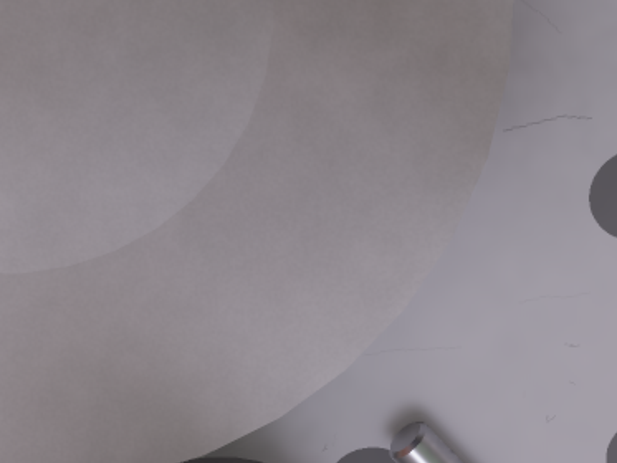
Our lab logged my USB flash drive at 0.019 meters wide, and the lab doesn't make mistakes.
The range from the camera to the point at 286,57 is 0.227 meters.
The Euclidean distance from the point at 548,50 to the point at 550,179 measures 0.025 meters.
